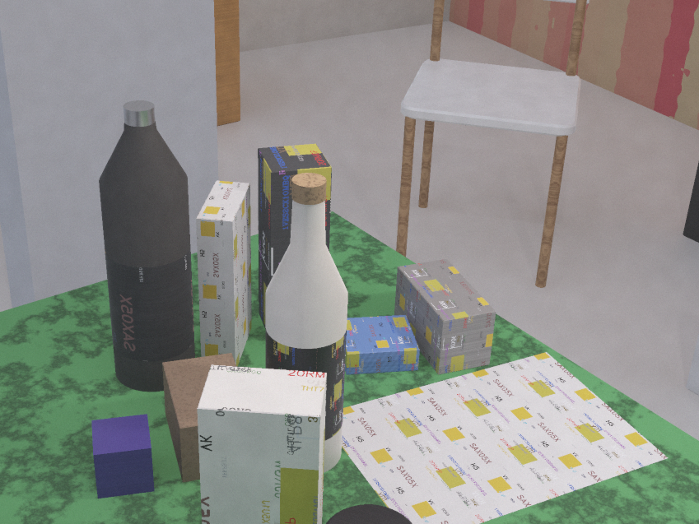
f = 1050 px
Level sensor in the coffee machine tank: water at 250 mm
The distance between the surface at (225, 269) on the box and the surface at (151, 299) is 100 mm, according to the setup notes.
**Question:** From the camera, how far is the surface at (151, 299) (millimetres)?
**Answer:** 1284 mm

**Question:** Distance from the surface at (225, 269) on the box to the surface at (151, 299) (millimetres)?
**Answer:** 100 mm

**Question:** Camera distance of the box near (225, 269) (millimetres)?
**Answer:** 1319 mm

